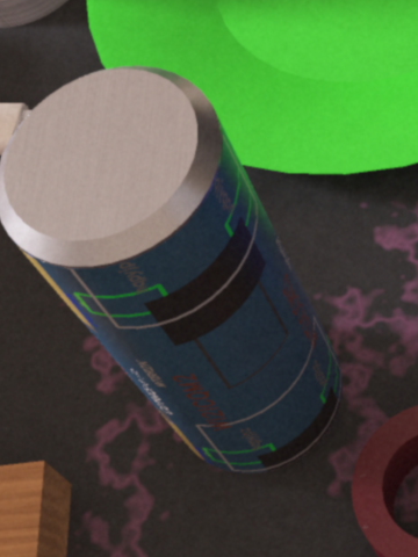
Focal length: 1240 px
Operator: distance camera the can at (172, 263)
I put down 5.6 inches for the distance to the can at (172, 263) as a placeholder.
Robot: about 10.6 inches
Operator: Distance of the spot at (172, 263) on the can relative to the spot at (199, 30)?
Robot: about 8.1 inches
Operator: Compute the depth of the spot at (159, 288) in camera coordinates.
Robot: about 10.8 inches
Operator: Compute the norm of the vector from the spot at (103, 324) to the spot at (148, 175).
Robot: about 1.7 inches
